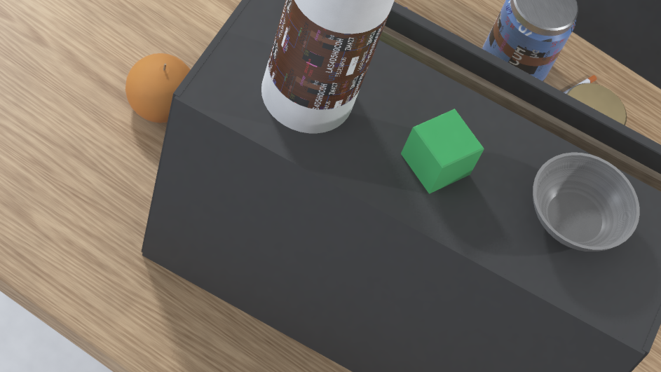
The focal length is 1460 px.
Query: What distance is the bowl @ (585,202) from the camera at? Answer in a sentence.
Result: Along the camera's viewing axis, the bowl @ (585,202) is 1.37 m out.
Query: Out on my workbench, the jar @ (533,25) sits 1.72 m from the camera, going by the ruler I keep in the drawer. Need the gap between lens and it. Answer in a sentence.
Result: The jar @ (533,25) has a depth from the camera of 1.72 m.
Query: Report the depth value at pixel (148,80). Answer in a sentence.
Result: The range from the camera to pixel (148,80) is 1.64 m.
